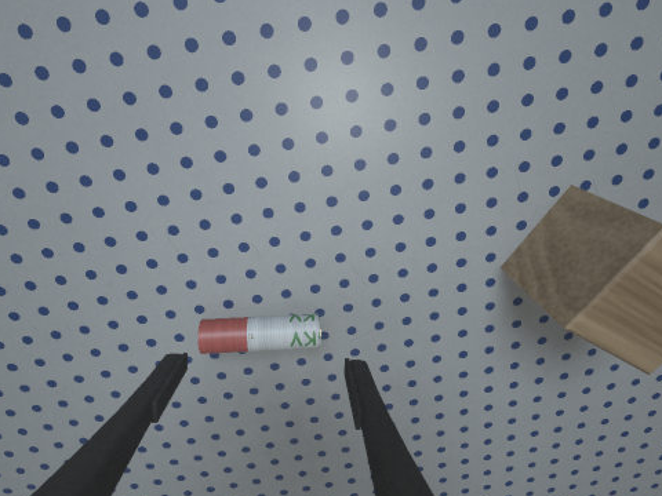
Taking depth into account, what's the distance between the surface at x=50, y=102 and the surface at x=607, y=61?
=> 25.4 cm
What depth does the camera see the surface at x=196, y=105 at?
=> 16.8 cm
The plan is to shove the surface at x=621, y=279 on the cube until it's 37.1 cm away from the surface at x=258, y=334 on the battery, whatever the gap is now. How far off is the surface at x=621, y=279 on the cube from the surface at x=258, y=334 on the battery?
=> 16.4 cm
